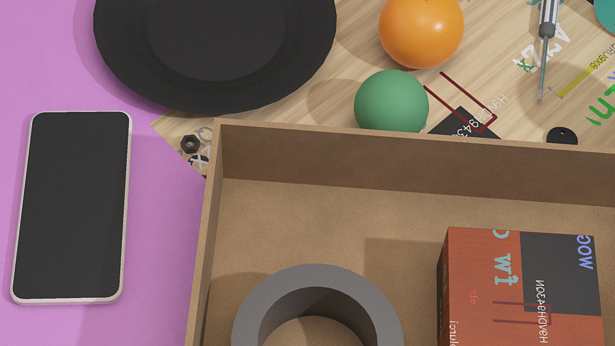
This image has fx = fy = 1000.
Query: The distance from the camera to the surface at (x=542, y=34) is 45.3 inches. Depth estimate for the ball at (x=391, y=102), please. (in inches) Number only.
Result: 39.9
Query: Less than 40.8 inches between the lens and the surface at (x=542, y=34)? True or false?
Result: false
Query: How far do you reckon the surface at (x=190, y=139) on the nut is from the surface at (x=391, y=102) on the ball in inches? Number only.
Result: 8.6
